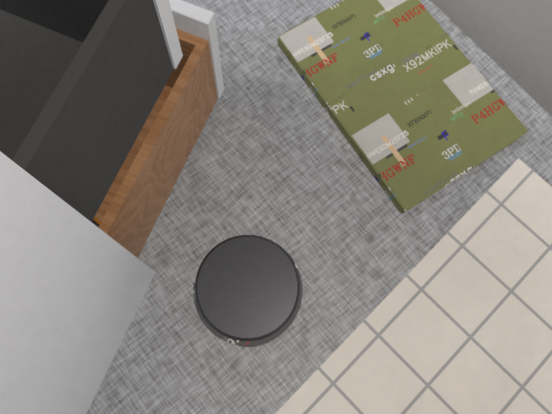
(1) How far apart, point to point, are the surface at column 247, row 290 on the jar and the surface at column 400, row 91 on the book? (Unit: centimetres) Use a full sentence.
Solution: The 3D distance between the surface at column 247, row 290 on the jar and the surface at column 400, row 91 on the book comes to 27.9 cm.
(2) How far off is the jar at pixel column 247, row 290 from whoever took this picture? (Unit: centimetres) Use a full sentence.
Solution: In camera coordinates, the jar at pixel column 247, row 290 has a depth of 39.3 cm.
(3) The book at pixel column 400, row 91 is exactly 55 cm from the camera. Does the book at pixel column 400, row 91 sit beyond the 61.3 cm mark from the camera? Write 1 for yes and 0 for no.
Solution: 0
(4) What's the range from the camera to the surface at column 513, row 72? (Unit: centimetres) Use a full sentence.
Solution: Measured from the camera, the surface at column 513, row 72 is 91 cm away.
